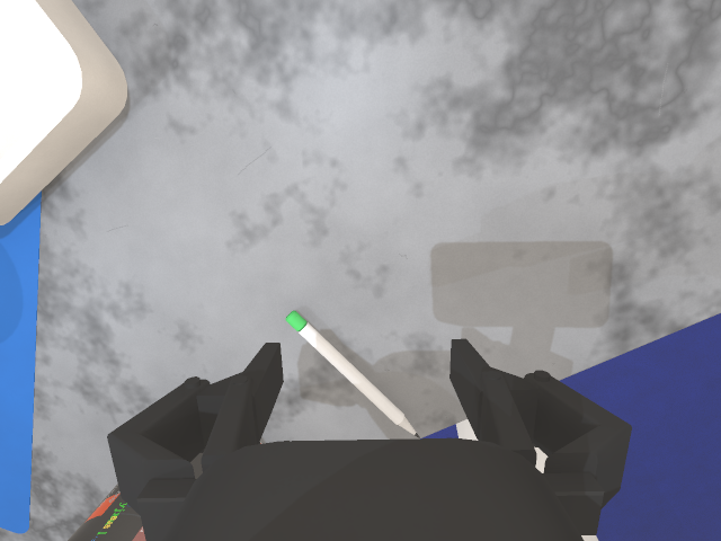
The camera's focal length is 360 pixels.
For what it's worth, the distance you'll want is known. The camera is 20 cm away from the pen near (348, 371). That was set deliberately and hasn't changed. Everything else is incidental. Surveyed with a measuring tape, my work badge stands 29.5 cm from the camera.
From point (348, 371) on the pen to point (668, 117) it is 19.1 cm.
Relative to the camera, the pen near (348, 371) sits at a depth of 20 cm.
